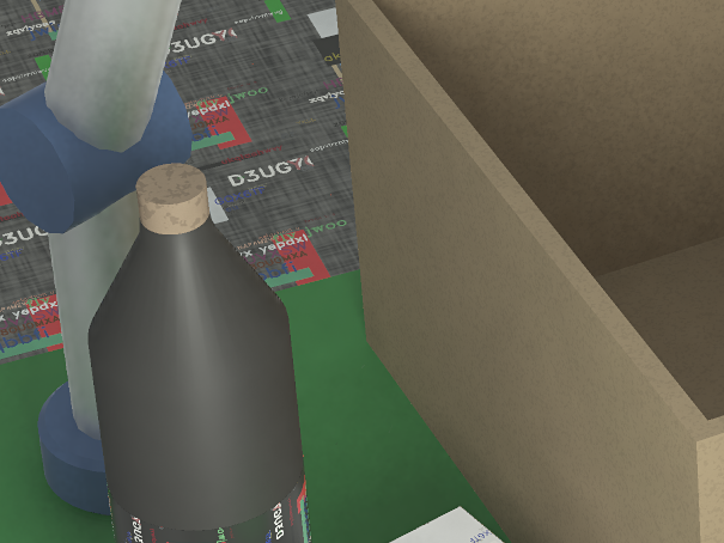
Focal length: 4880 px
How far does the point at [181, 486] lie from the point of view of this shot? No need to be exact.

2.1 meters.

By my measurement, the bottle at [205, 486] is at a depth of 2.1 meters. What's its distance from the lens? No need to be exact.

2.1 meters.

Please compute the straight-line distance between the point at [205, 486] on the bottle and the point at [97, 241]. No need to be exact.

0.2 meters.

